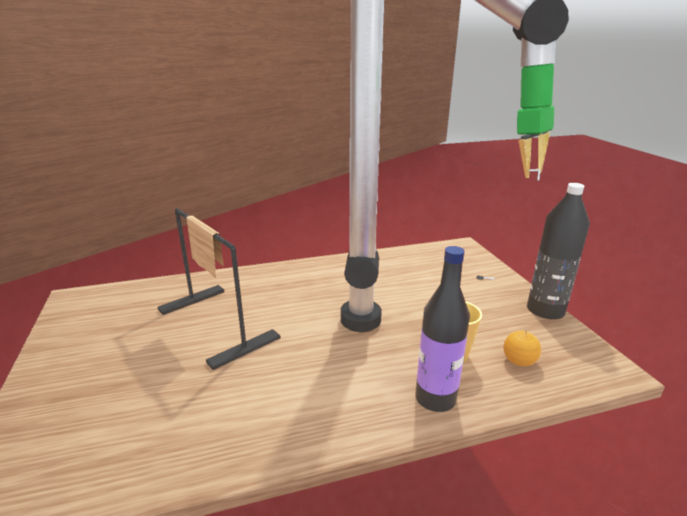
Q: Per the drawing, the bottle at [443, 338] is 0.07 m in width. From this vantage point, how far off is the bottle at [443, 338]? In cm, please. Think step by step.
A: Actual span = 7.0 cm (your figure)
Edge pixels: (421, 326), (467, 331)
Span in the image = sqrt((467 - 421)**2 + (331 - 326)**2) = 46 px
Focal length ~ 460 px
Depth = focal length * actual span / span in the image = 460 * 7.0 / 46 = 70.0 cm
